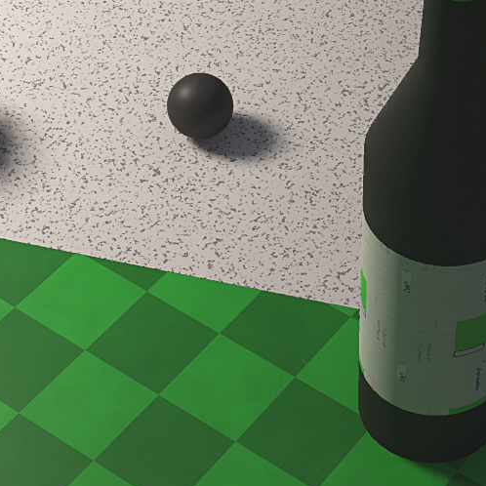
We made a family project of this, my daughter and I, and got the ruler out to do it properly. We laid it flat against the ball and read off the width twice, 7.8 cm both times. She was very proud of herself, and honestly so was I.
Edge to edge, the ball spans 7.8 cm.
